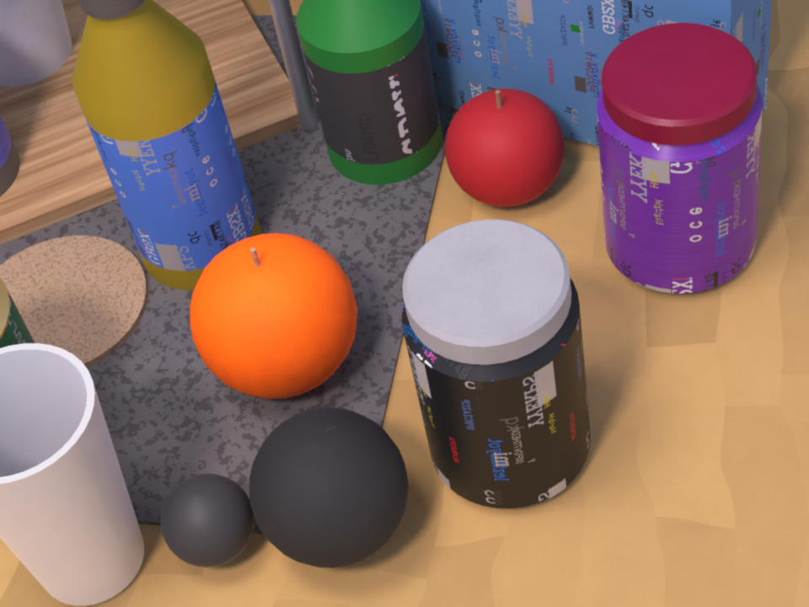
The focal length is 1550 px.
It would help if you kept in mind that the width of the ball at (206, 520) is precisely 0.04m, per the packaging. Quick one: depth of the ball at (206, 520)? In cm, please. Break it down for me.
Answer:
Physical span ~ 4.0 cm (given)
Edges: (161, 520), (253, 520)
Span in pixels = 253 - 161 = 92 px
Distance = focal length * physical span / span in pixels = 1550 * 4.0 / 92 = 67.4 cm
